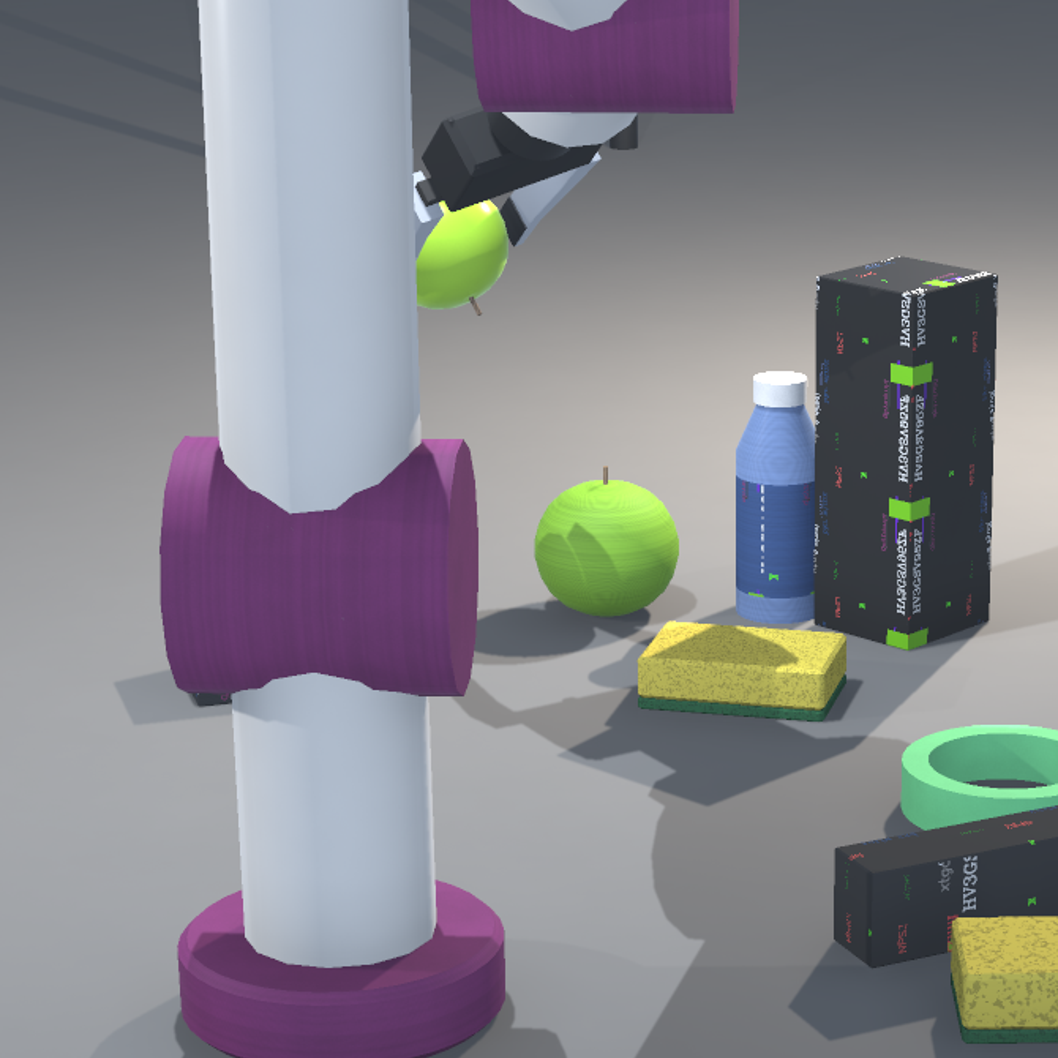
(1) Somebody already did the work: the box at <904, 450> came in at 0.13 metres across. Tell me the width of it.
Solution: 0.13 metres.
